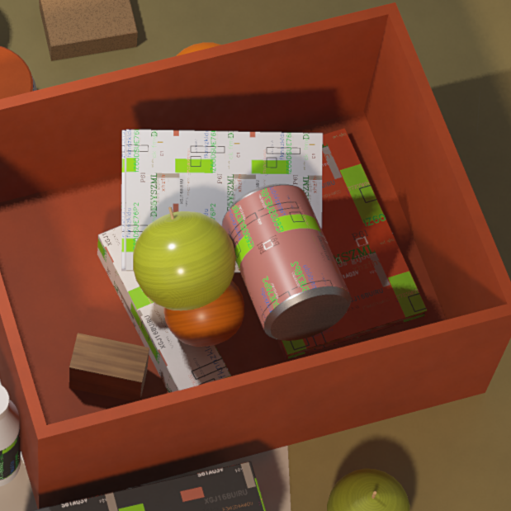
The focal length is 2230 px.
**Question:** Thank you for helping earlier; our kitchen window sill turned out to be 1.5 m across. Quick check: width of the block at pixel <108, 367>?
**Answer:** About 0.06 m

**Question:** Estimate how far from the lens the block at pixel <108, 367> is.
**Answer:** About 1.88 m

